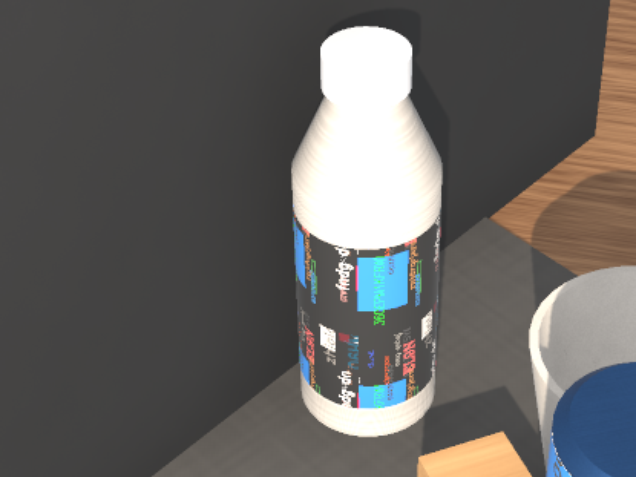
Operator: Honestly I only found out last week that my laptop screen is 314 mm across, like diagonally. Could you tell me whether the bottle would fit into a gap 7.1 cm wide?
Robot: yes
